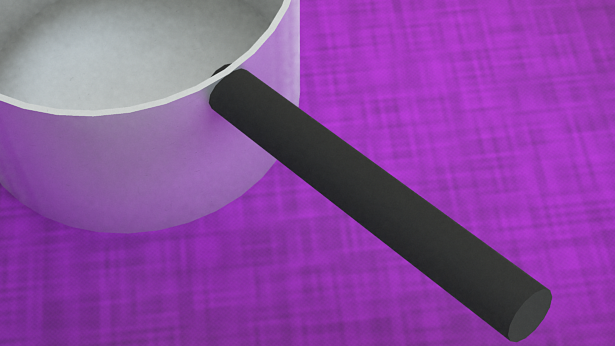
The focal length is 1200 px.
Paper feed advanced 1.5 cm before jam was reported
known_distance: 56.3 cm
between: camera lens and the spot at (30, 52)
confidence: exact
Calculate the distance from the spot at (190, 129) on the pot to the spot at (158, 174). 2.7 cm
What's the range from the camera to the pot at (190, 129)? 45.9 cm
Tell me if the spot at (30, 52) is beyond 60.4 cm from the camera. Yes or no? no
